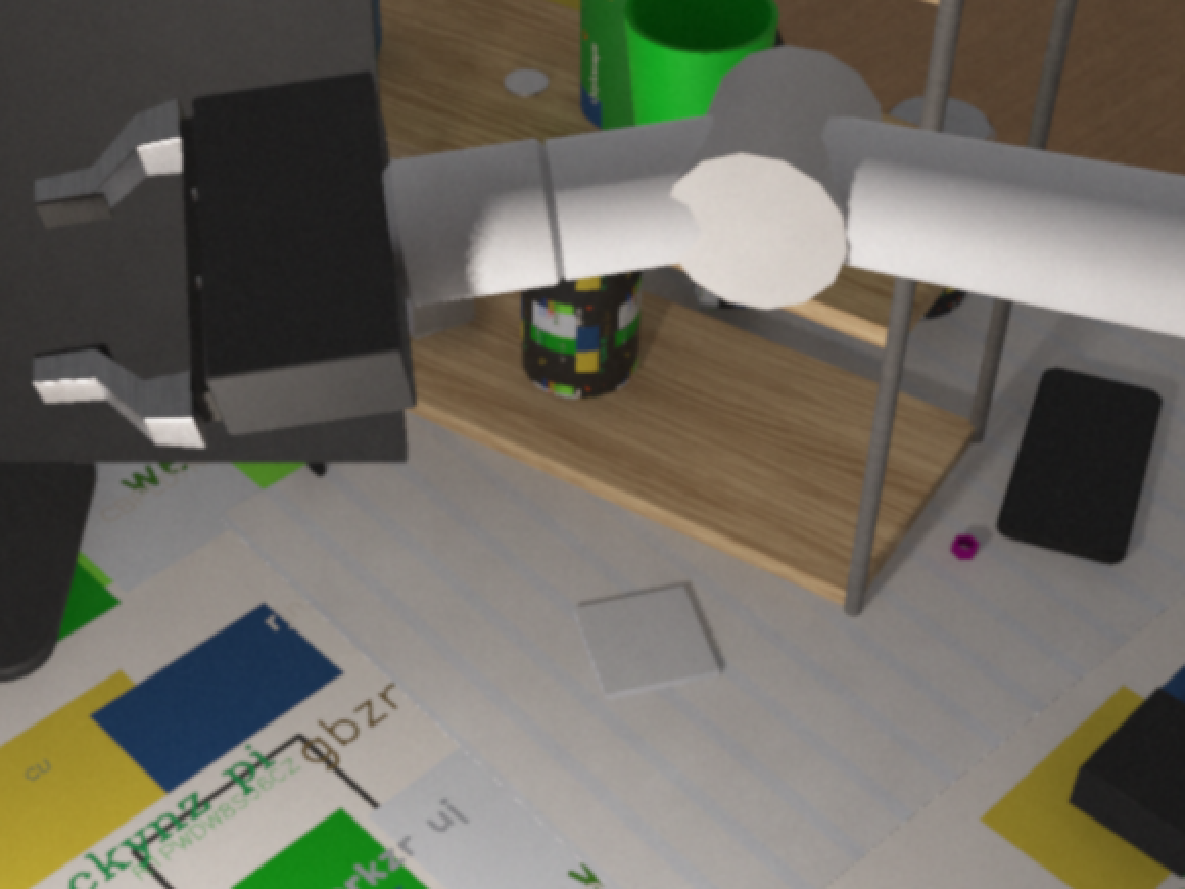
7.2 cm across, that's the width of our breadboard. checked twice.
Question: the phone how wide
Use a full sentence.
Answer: The phone measures 6.7 cm across.

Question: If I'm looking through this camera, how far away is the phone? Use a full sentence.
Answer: Along the camera's viewing axis, the phone is 106.5 cm out.

